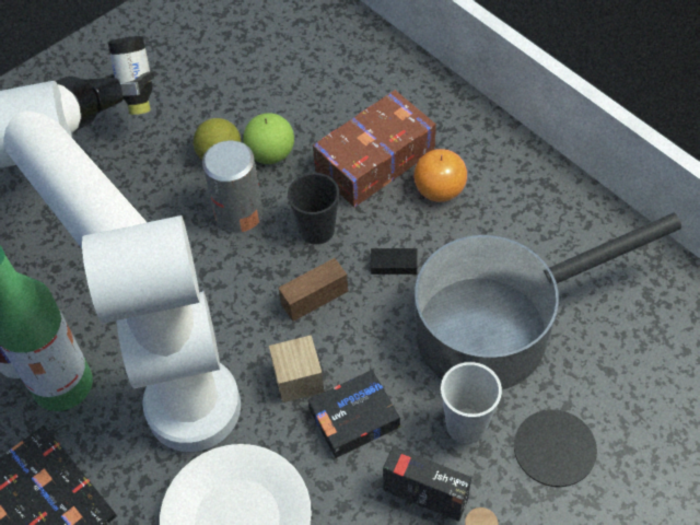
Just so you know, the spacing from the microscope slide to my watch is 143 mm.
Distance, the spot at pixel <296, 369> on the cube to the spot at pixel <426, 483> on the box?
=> 213 mm
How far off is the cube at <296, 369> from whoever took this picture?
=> 1281 mm
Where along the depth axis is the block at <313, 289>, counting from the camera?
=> 1354 mm
